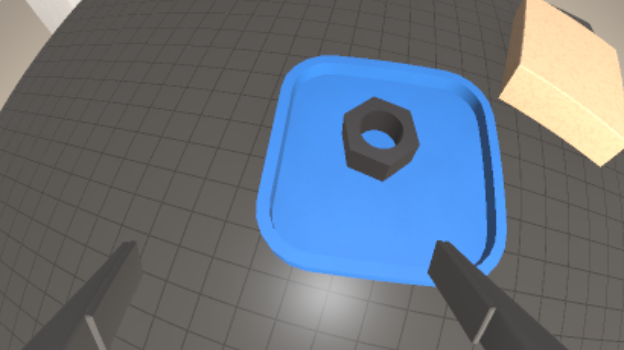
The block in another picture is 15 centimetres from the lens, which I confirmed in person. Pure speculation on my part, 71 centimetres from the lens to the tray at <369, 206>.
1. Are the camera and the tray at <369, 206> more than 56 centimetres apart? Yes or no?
no
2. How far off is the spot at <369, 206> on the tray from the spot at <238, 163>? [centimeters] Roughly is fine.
8
